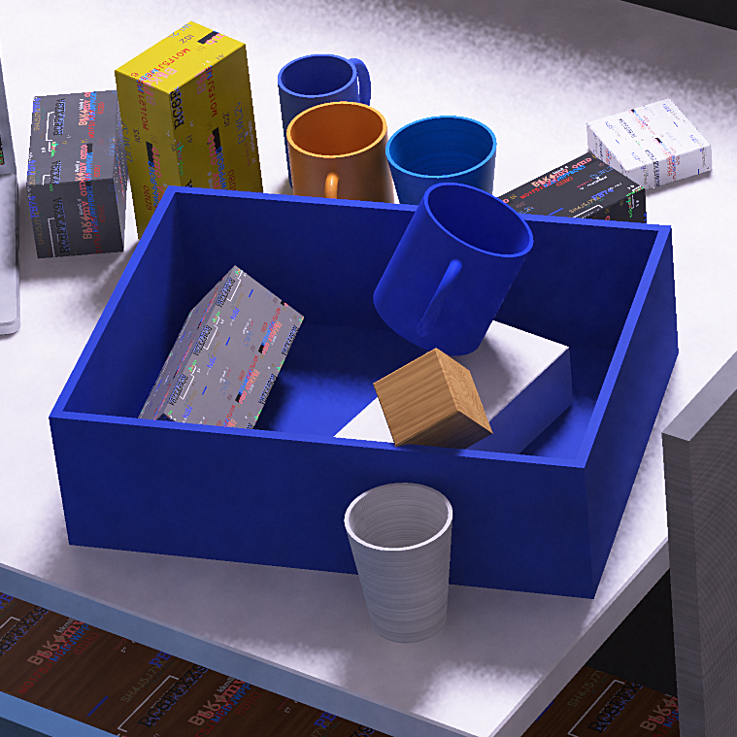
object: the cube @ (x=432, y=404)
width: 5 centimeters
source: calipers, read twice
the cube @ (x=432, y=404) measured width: 5 centimeters
